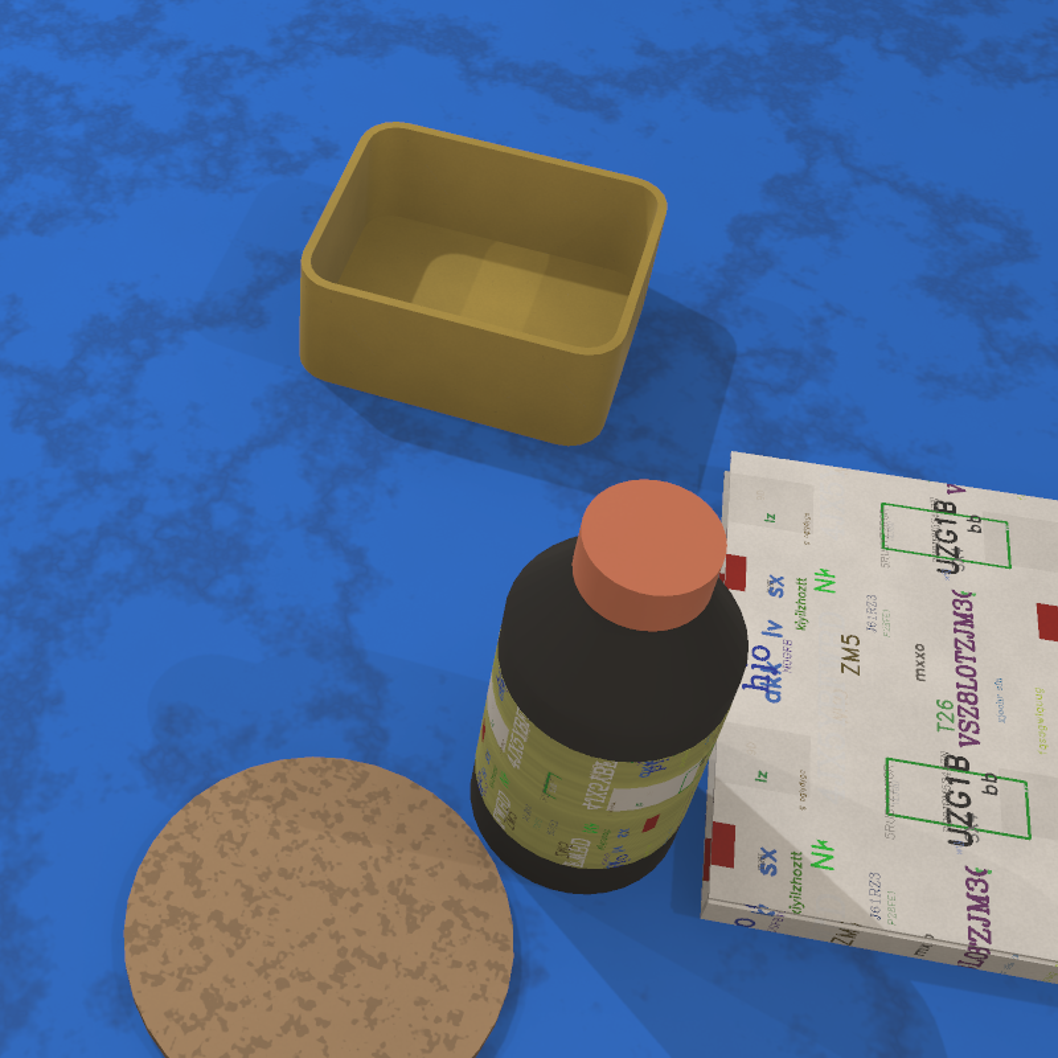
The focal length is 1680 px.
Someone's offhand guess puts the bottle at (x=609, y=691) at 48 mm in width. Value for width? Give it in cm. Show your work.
Distance ~ 37.2 cm
Edge pixels: (499, 640), (719, 730)
Span in the image = sqrt((719 - 499)**2 + (730 - 640)**2) = 238 px
Actual span = distance * span in the image / focal length = 37.2 * 238 / 1680 = 5.3 cm
